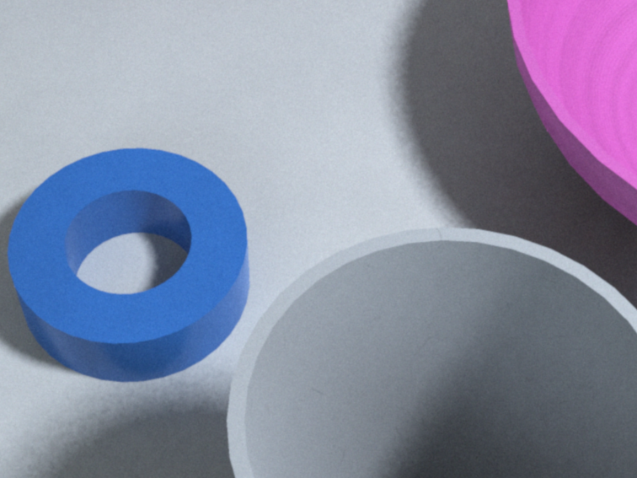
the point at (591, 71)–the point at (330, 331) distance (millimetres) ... 159
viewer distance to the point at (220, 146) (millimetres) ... 378
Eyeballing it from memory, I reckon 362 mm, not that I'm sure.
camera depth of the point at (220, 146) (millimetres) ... 378
